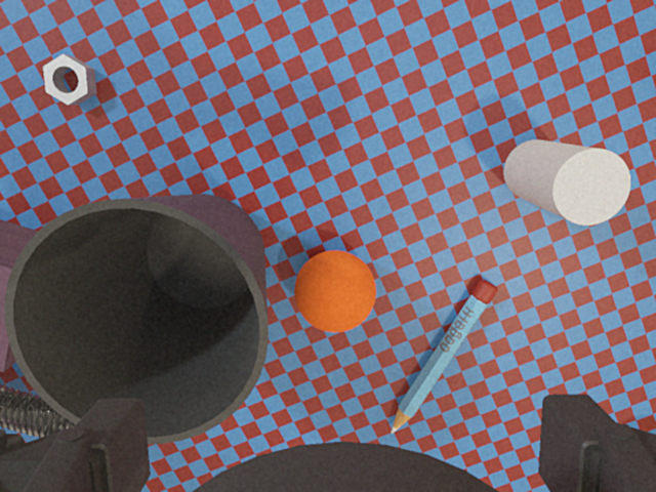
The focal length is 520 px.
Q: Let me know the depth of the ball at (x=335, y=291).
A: 23.5 centimeters
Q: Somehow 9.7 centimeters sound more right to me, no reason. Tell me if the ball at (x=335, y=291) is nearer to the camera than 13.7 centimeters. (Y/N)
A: N
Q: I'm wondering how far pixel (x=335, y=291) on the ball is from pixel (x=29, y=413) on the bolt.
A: 16.7 centimeters
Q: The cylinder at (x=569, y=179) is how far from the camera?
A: 20 centimeters
